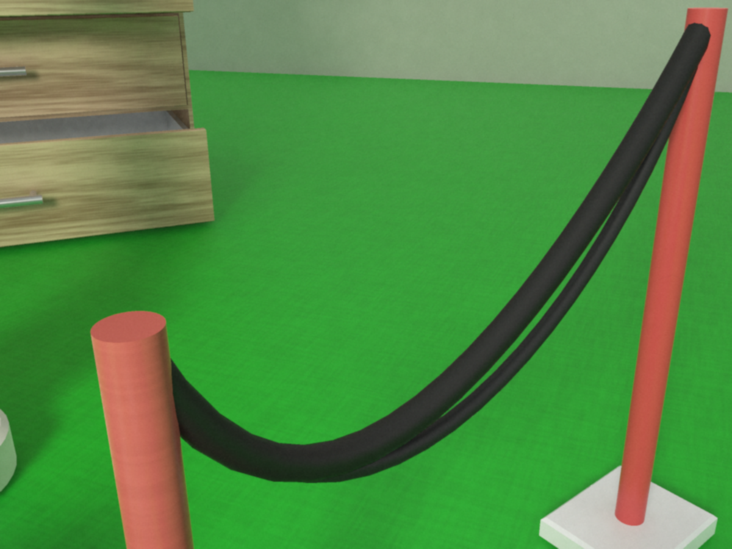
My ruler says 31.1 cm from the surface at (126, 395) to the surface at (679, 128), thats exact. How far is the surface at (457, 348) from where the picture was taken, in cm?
It's 74.6 cm away.
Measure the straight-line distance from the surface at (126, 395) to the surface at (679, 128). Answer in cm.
I get 31.1 cm.
